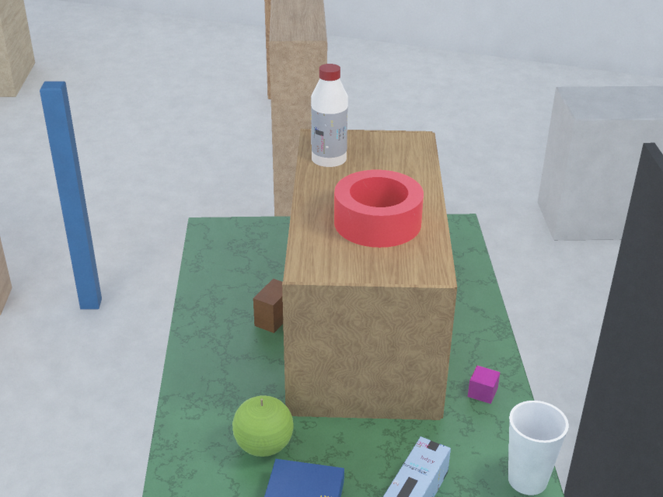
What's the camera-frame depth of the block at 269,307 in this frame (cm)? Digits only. 134.7
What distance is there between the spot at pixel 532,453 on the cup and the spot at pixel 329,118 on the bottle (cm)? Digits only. 53.4
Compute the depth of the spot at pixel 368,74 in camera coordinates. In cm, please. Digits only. 427.3
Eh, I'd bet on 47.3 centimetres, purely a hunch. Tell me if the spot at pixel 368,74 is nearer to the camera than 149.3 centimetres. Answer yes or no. no
